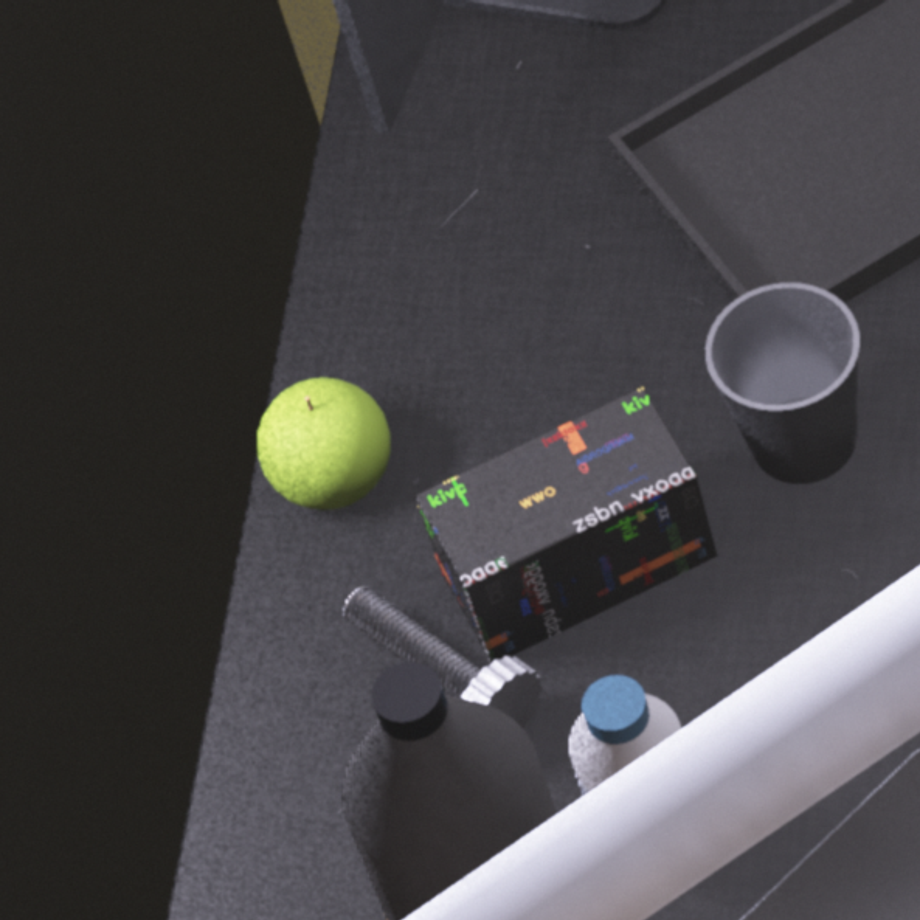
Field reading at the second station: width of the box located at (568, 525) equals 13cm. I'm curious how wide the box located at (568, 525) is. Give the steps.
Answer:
Actual size = 13.0 cm (given)
So the width is 13.0 cm.
